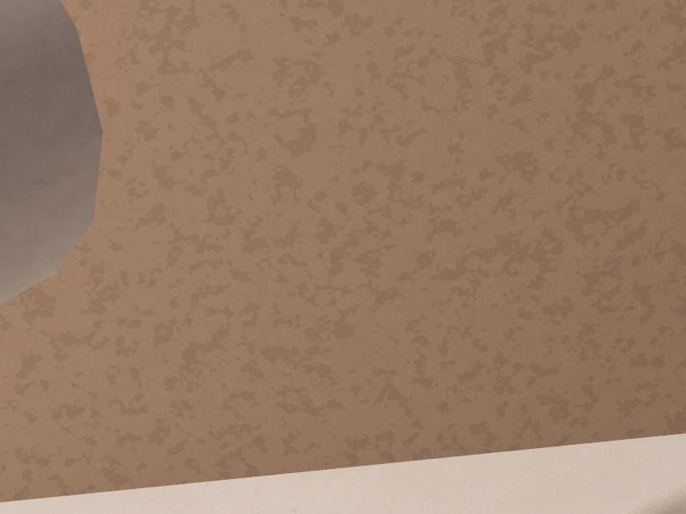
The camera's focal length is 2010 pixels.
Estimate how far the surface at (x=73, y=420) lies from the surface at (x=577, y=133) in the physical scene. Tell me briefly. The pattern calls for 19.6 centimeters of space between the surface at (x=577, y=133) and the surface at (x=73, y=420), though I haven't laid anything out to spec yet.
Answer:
Roughly 15.3 centimeters.
